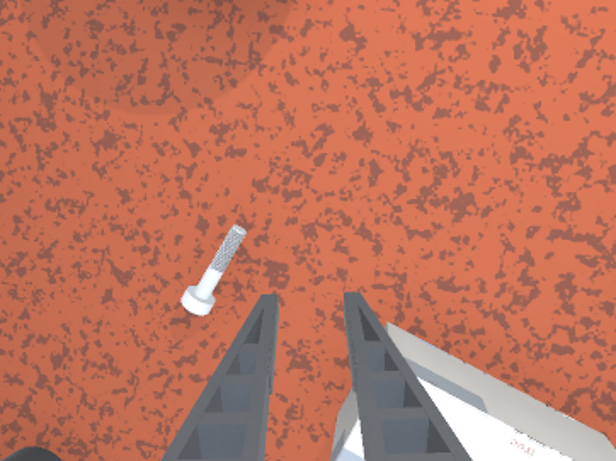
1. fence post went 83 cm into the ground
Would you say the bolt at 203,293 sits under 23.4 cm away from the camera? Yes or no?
No
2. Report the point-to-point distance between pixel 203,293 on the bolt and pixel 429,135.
About 16.4 cm
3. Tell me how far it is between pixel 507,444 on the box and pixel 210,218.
About 20.2 cm
